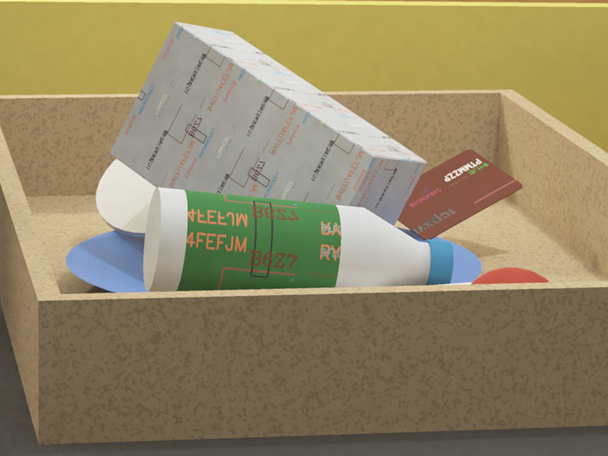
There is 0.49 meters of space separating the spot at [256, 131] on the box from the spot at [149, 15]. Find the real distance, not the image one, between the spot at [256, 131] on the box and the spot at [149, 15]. 0.49 meters
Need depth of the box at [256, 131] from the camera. 1.59 meters
